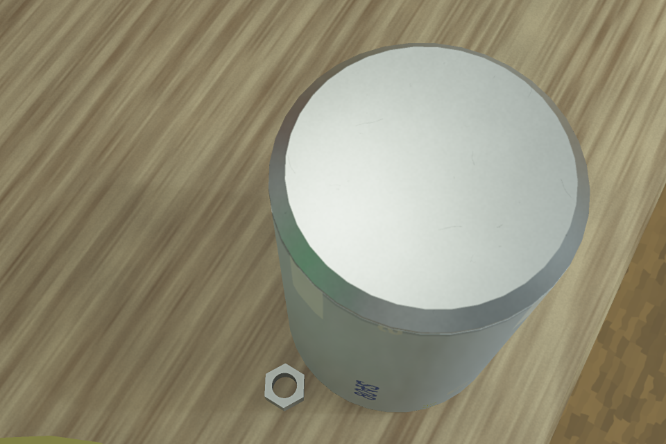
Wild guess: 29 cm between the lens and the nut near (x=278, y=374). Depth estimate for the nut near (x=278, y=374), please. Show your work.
True size ≈ 1.3 cm
Opposite edges: (265, 386), (303, 388)
Size in pixels = √((303 - 265)² + (388 - 386)²) = 38 px
Focal length ≈ 790 px
Depth = focal length · true size / size in pixels = 790 · 1.3 / 38 = 27.0 cm
